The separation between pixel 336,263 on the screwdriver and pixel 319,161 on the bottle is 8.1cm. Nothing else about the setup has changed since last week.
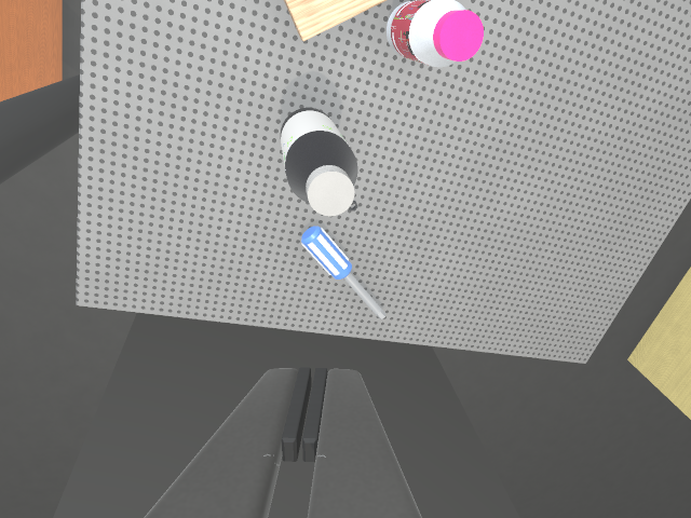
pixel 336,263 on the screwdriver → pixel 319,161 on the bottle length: 8.1cm
